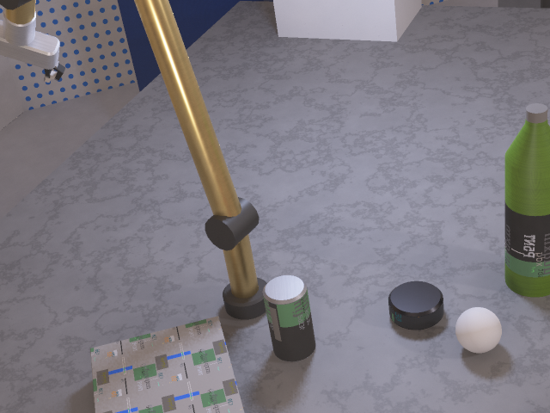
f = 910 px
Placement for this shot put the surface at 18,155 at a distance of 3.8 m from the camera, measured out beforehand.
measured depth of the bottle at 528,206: 1.47 m
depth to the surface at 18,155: 3.8 m
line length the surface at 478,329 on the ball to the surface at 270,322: 0.33 m
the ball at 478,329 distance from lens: 1.43 m
